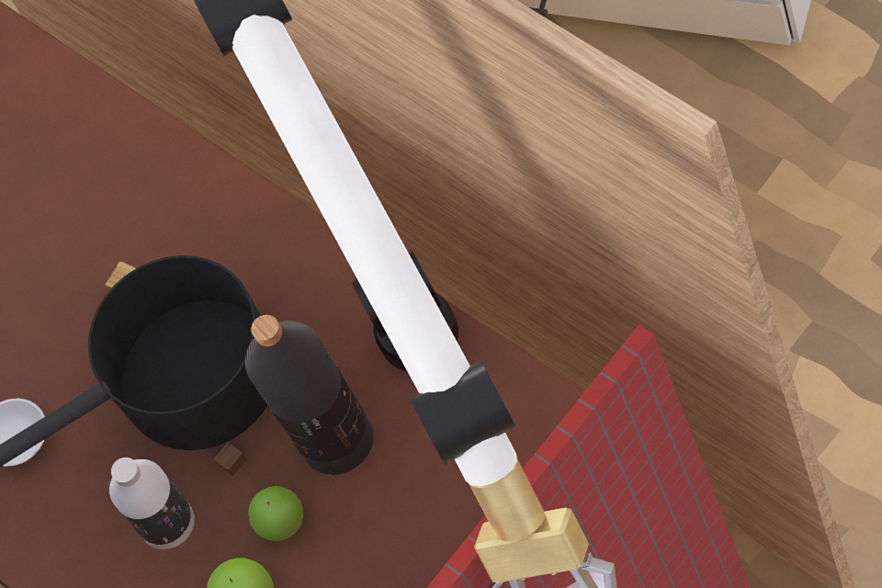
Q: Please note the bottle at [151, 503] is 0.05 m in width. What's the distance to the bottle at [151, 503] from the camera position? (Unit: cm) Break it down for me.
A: Actual size ≈ 5.0 cm (your figure)
Edge pixels: (127, 519), (172, 482)
Size in pixels = √((172 - 127)² + (519 - 482)²) = 58 px
Focal length ≈ 3150 px
Depth = focal length × actual size / size in pixels = 3150 × 5.0 / 58 = 271.6 cm
